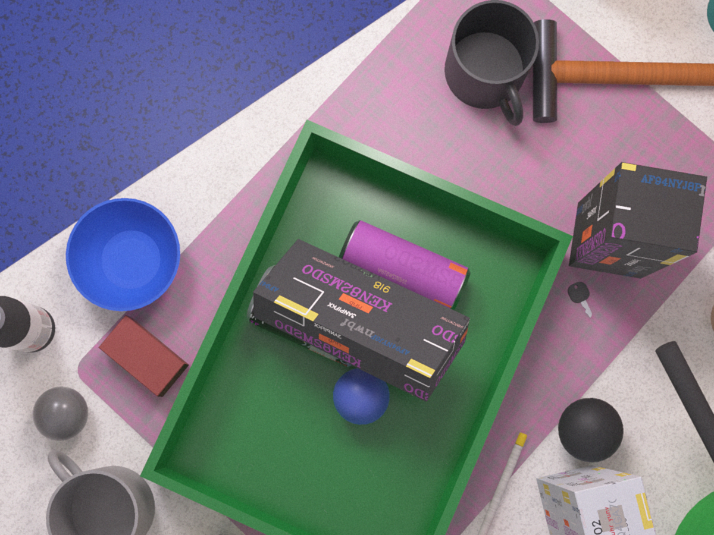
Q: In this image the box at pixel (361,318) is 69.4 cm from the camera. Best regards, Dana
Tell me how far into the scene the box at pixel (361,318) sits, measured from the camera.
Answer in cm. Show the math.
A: Distance ≈ 69.4 cm, as given
Answer: 69.4 cm
